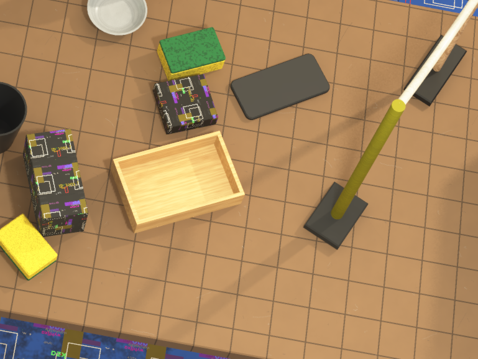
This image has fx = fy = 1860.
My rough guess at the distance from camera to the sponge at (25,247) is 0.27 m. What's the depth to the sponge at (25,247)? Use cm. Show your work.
True size ≈ 8.9 cm
Edges: (7, 224), (43, 269)
Size in the image = √((43 - 7)² + (269 - 224)²) = 58 px
Distance = focal length · true size / size in the image = 1860 · 8.9 / 58 = 285.4 cm
